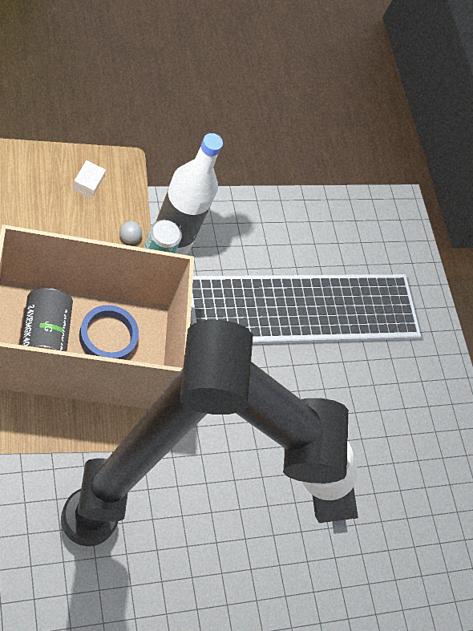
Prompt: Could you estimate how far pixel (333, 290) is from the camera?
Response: About 1.72 m.

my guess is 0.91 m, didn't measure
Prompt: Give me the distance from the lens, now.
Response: About 1.72 m.

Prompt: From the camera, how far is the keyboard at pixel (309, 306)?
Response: About 1.69 m.

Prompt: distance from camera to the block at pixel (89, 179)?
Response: About 1.67 m.

